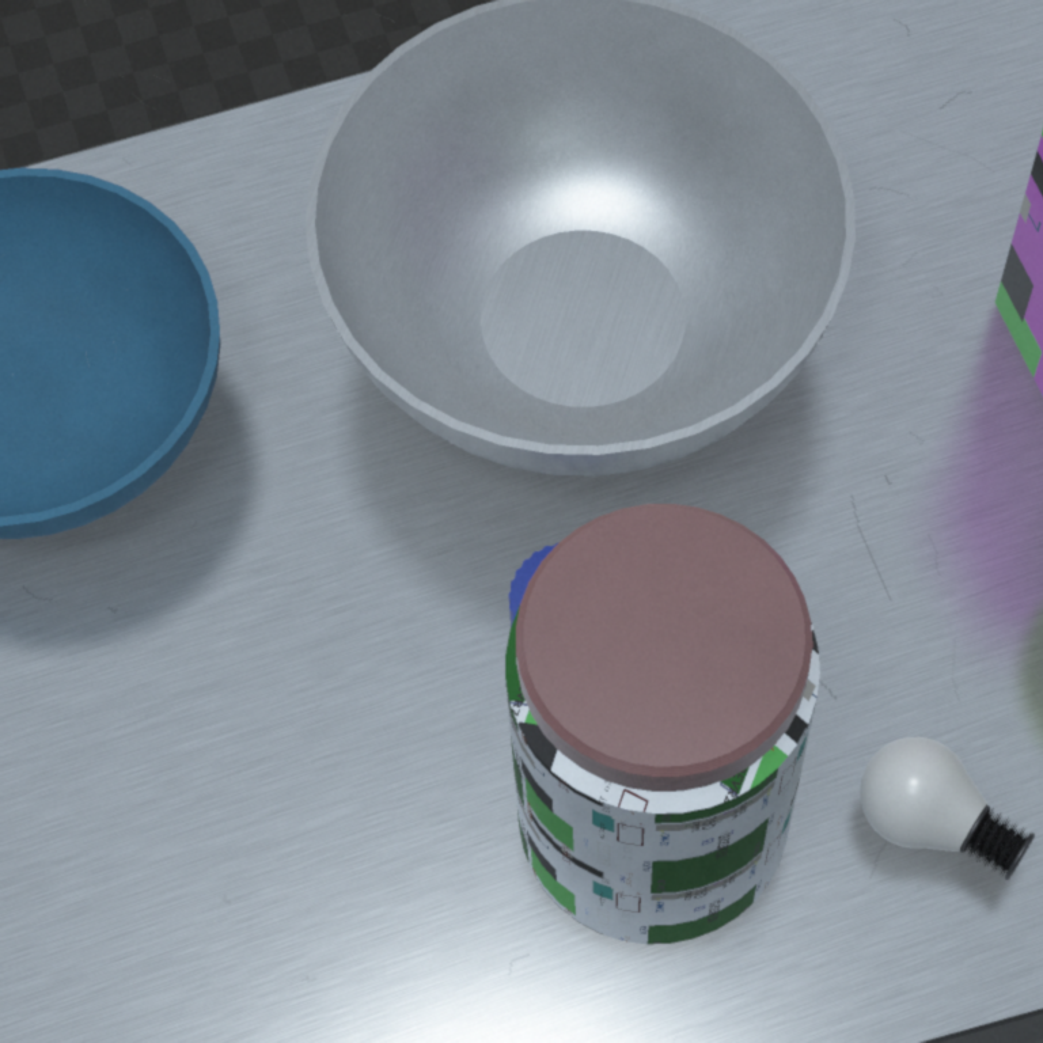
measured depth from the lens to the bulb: 74 centimetres
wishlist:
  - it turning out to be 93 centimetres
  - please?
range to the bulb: 74 centimetres
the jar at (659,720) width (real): 8 centimetres
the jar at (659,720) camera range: 62 centimetres
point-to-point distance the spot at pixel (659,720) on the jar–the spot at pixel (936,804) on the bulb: 14 centimetres
